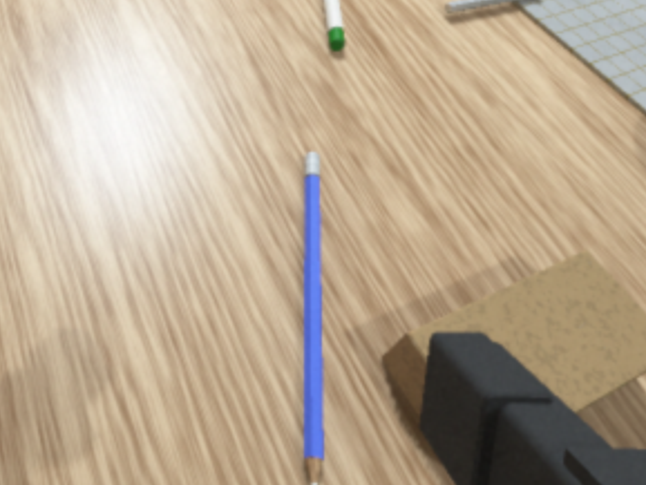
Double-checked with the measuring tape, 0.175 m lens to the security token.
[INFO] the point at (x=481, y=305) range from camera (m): 0.25
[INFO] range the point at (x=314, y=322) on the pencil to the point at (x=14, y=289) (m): 0.117
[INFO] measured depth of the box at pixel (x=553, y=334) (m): 0.253
